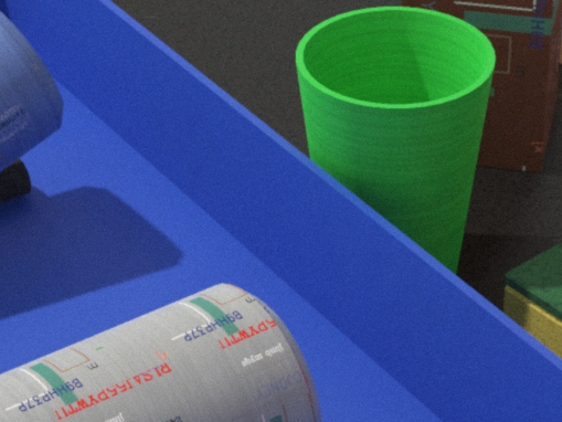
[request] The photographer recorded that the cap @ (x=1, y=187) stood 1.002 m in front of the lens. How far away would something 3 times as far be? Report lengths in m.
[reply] 3.006m
